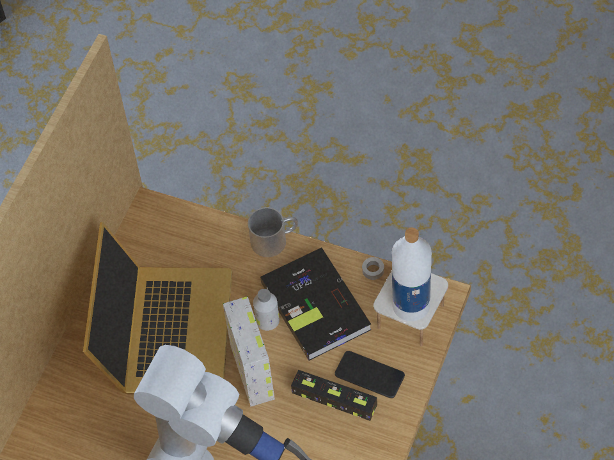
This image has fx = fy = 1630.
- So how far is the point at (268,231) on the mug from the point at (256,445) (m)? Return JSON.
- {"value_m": 0.83}
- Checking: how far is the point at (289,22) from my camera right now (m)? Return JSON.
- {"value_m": 5.25}
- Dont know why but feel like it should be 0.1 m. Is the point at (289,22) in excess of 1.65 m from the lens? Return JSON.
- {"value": true}
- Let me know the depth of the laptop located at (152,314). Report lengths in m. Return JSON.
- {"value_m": 3.93}
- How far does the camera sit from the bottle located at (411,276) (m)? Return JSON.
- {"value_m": 3.61}
